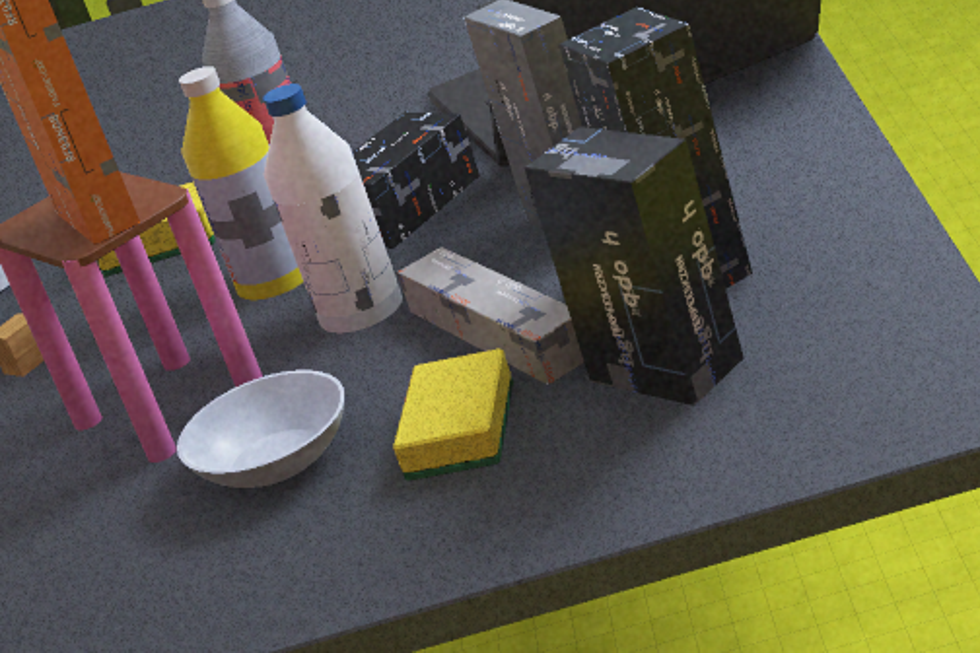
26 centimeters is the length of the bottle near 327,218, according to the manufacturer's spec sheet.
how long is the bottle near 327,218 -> 26 centimeters.
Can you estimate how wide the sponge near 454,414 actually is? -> Approx. 10 centimeters.
